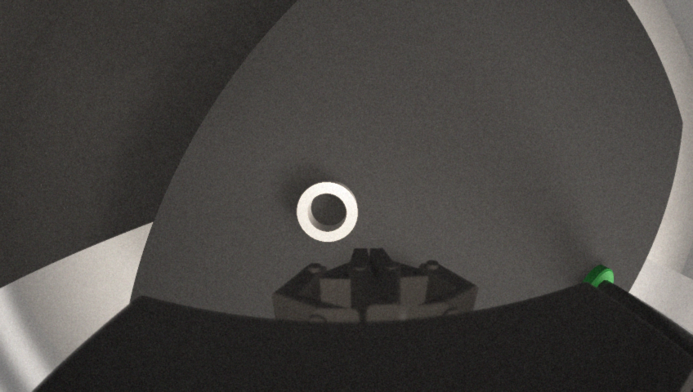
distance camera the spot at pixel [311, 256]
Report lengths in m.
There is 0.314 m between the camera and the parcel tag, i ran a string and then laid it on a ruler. 0.227 m
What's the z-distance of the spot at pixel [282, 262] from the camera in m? 0.229 m
